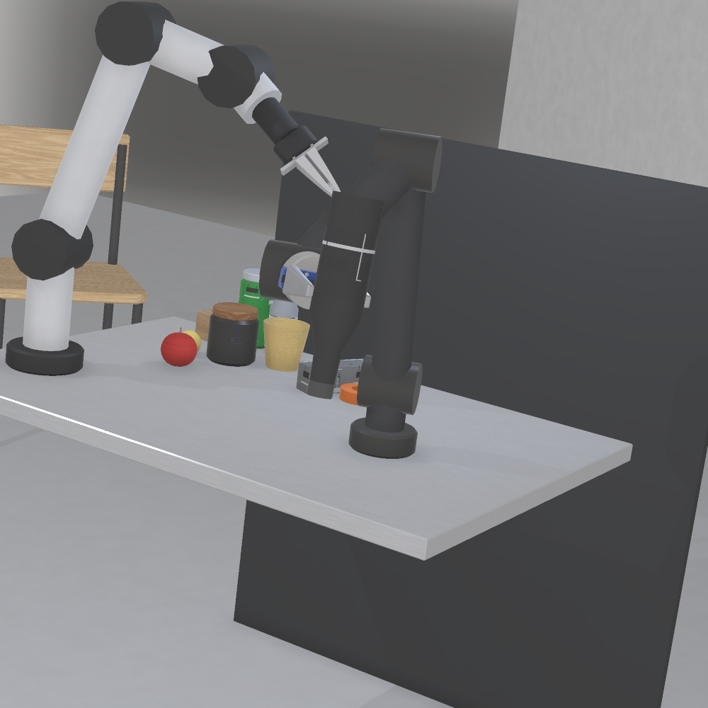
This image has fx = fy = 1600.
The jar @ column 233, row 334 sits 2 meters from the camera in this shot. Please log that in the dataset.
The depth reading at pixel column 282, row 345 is 2.01 meters.
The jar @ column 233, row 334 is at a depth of 2 meters.
